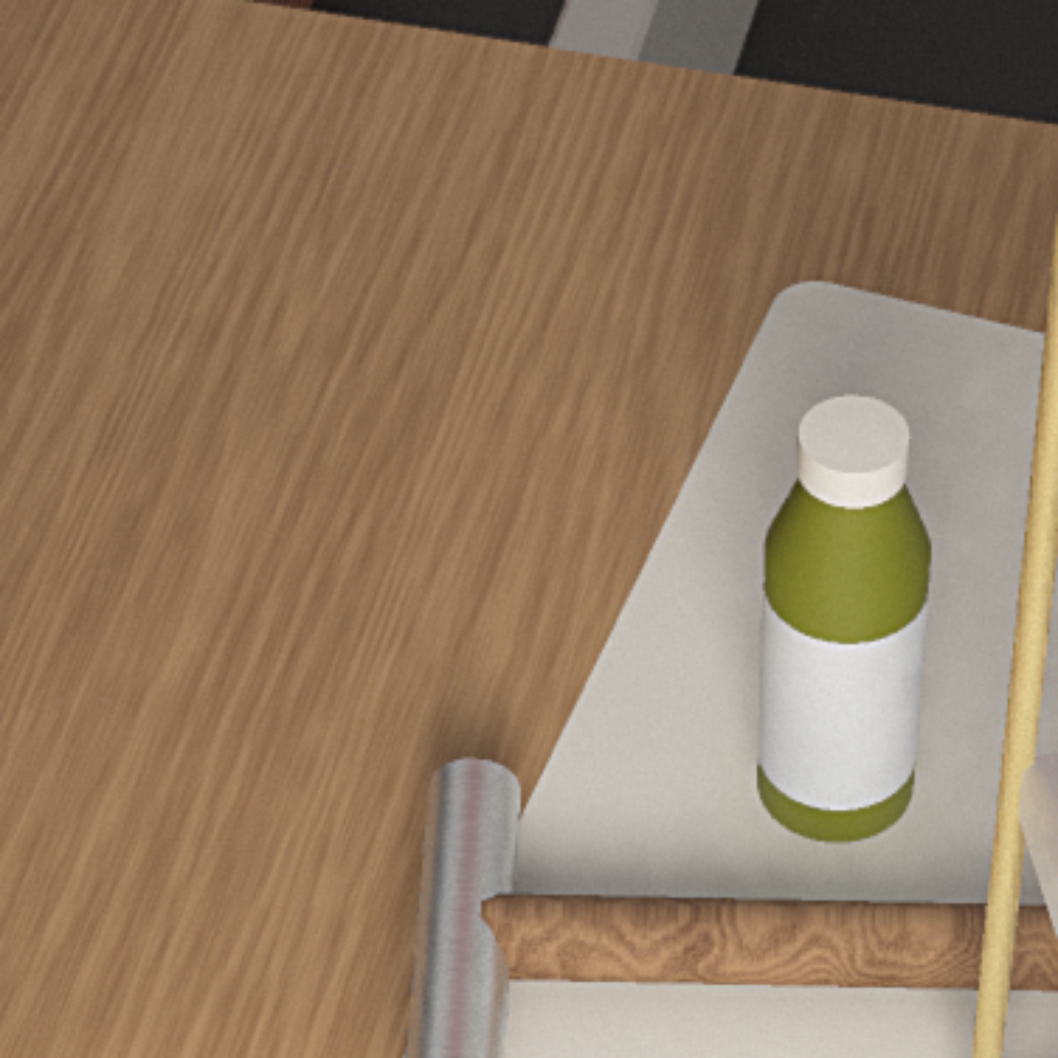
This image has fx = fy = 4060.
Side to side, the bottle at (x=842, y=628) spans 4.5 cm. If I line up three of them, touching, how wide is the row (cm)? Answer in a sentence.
It works out to 13.5 cm.
